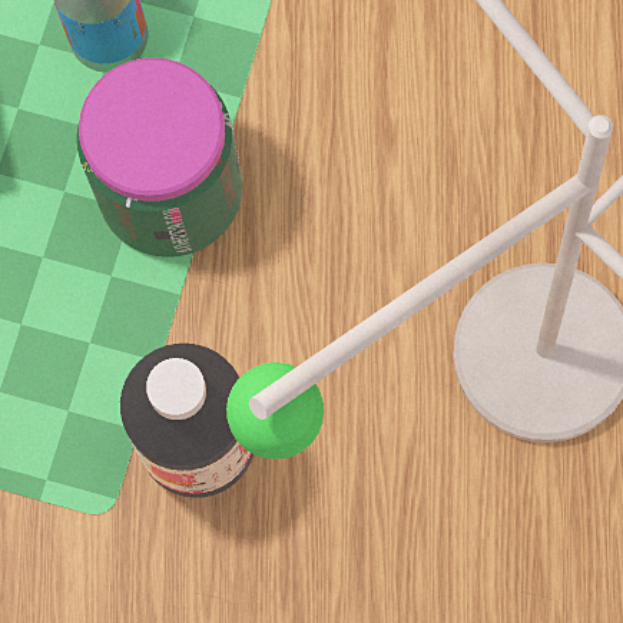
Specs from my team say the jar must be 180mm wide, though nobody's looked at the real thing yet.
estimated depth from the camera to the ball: 969mm.
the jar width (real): 83mm.
